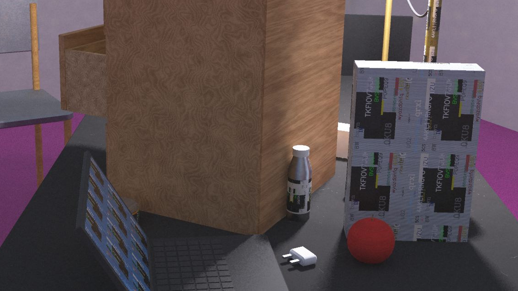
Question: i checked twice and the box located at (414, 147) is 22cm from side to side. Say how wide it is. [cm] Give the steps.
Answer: Physical size = 22.0 cm (from the question)
There's nothing to calculate: the width is 22.0 cm.
